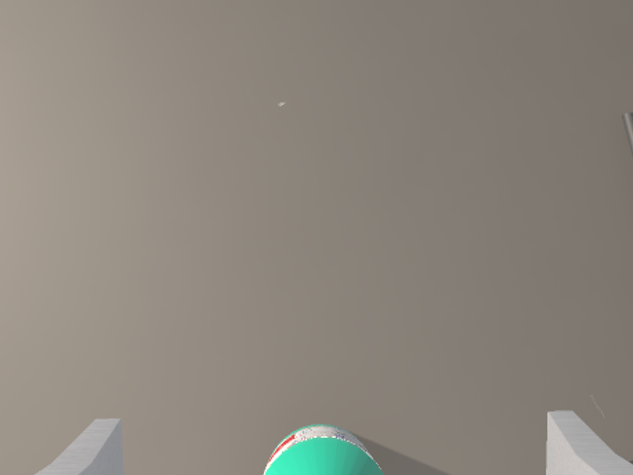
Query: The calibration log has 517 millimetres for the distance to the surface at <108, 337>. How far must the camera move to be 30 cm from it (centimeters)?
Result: 21.7
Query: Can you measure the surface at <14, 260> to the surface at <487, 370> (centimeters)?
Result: 30.5
